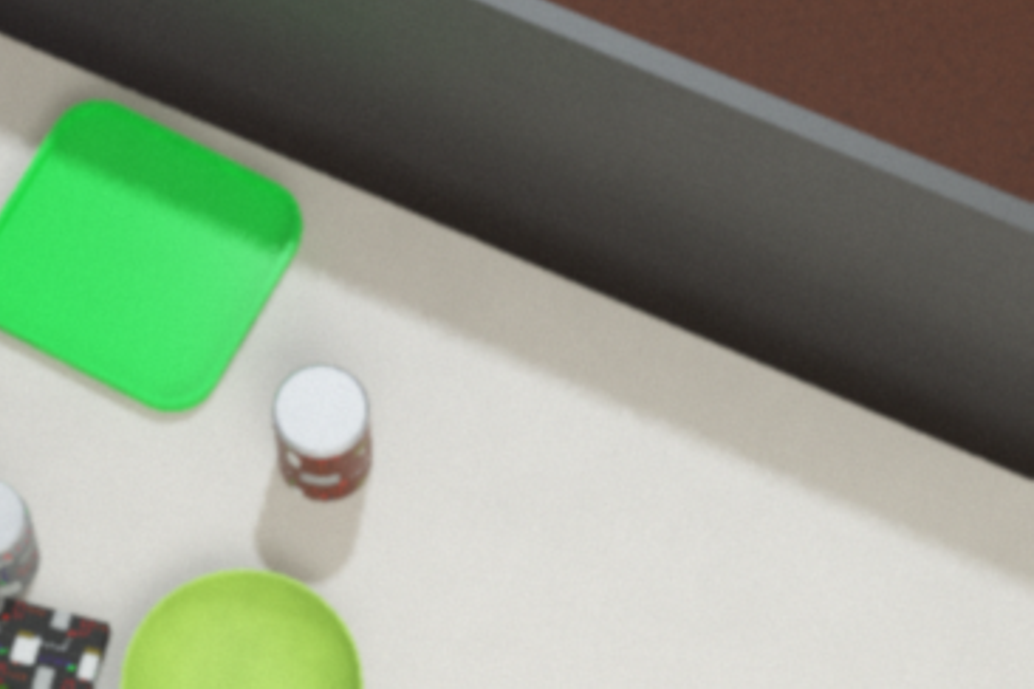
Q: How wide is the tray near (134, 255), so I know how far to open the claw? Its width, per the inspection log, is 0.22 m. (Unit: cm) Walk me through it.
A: True size ≈ 22.0 cm (your figure)
There's nothing to calculate: the width is 22.0 cm.
